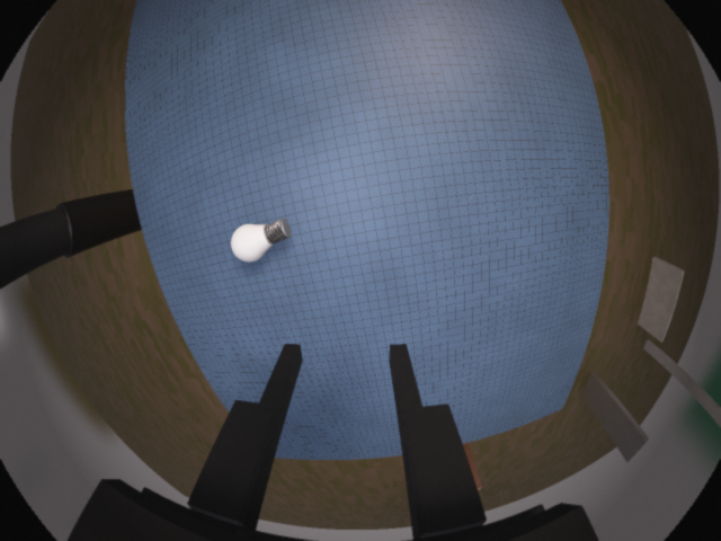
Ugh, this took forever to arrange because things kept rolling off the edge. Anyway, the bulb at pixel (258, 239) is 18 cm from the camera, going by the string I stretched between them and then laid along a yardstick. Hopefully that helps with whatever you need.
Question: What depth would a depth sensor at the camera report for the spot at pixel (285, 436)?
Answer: 30.3 cm

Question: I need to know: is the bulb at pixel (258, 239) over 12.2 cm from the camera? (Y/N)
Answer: Y

